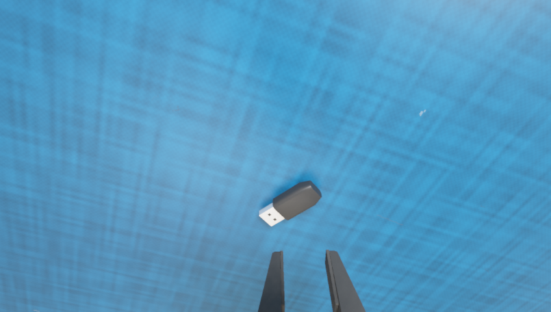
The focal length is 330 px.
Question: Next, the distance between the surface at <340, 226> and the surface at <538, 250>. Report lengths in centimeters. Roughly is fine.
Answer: 14 centimetres.

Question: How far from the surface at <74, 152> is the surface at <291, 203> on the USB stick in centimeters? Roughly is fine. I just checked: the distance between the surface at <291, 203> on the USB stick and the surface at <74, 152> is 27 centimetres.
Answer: 27 centimetres.

